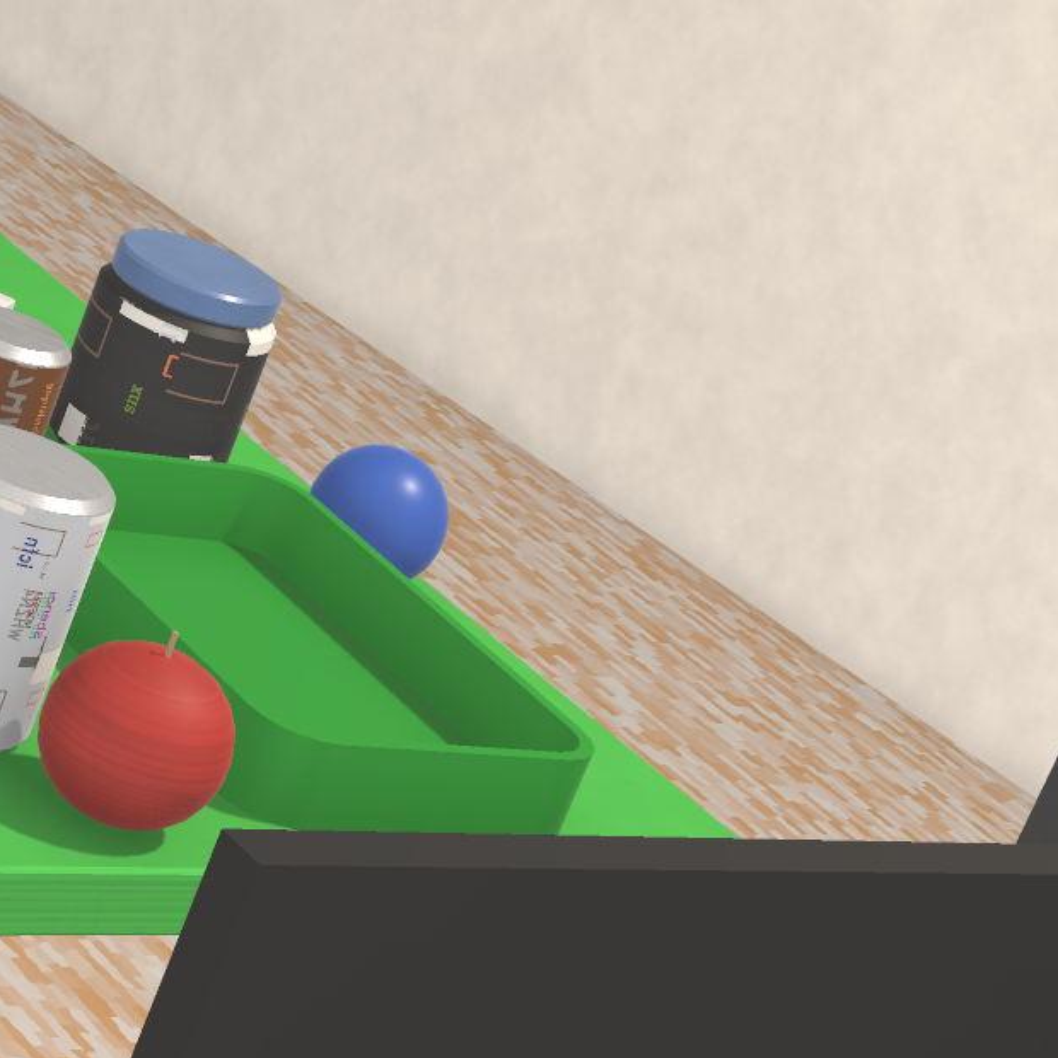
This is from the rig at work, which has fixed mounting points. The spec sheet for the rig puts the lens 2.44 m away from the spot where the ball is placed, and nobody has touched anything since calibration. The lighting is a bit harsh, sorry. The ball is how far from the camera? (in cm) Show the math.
Depth ≈ 244.0 cm (given)
There's nothing to calculate: the depth is 244.0 cm.
